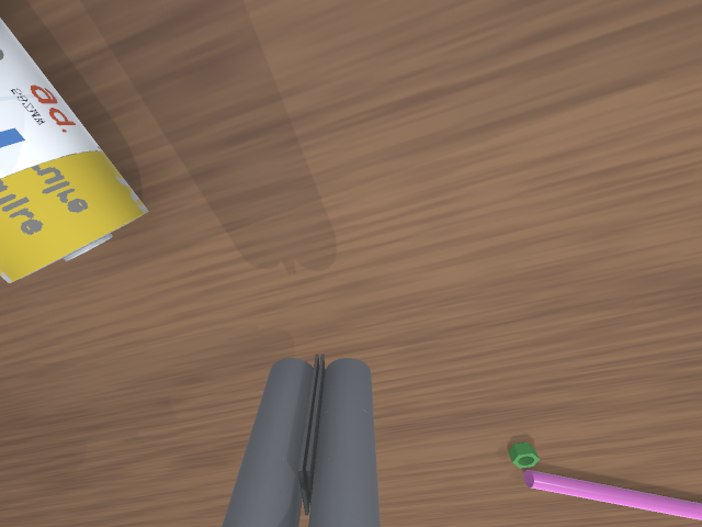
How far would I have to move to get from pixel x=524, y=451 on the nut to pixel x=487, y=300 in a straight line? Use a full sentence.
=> A straight line from pixel x=524, y=451 on the nut to pixel x=487, y=300 would be 7.9 cm long.
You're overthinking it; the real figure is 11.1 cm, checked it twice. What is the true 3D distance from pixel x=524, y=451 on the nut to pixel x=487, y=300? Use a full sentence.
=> The vector from pixel x=524, y=451 on the nut to pixel x=487, y=300 has a length of 11.1 cm.
